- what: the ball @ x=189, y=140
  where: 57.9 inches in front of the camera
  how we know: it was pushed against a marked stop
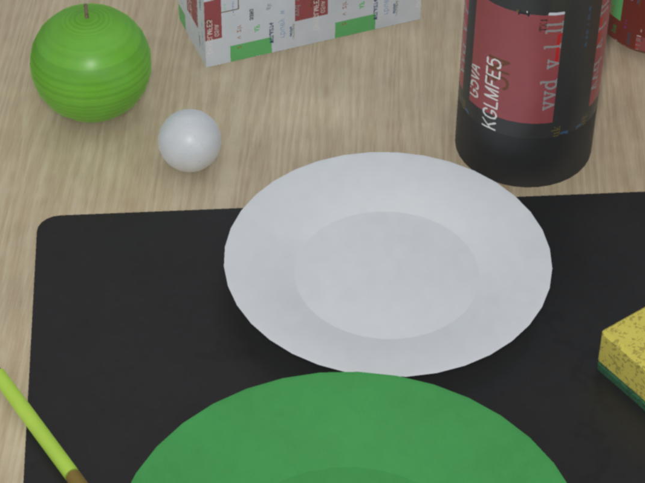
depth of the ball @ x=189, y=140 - 57.9 inches
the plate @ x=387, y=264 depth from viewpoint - 55.9 inches
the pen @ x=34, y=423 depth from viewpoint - 51.1 inches
